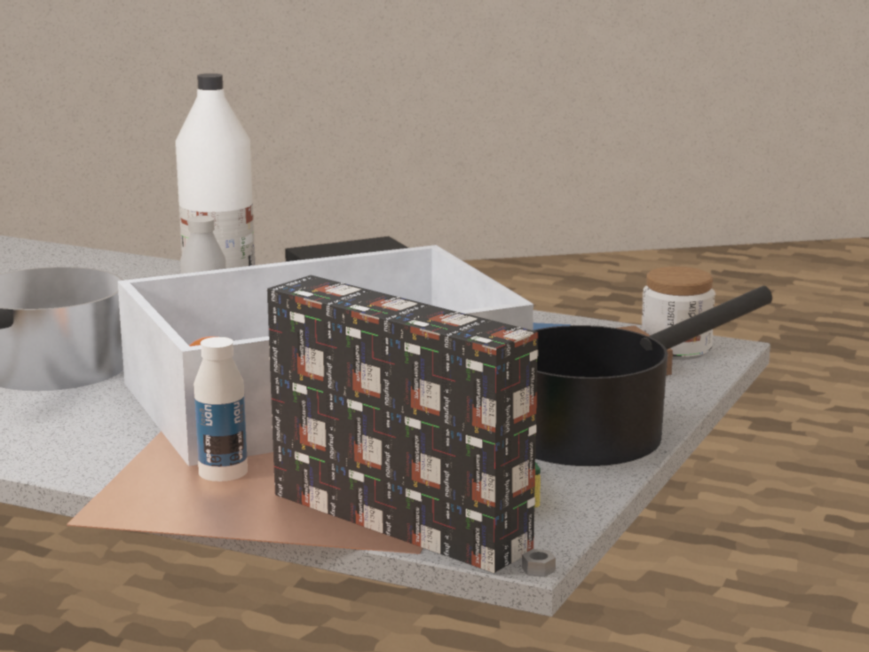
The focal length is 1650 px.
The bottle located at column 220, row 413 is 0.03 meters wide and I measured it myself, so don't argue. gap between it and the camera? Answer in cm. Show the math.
Physical size = 3.0 cm (as stated)
Edges: (195, 410), (244, 408)
Size in pixels = √((244 − 195)² + (410 − 408)²) = 49 px
Depth = focal length × physical size / size in pixels = 1650 × 3.0 / 49 = 101.0 cm
